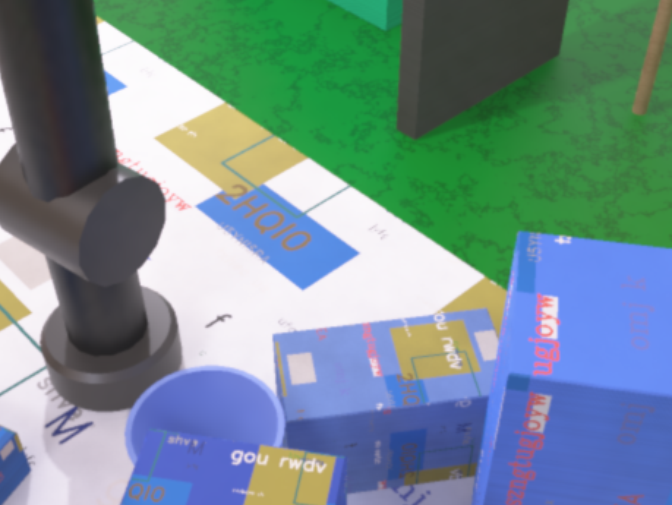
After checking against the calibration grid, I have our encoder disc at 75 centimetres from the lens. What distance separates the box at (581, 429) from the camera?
About 36.7 centimetres.

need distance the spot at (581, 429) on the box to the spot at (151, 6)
About 206.6 centimetres.

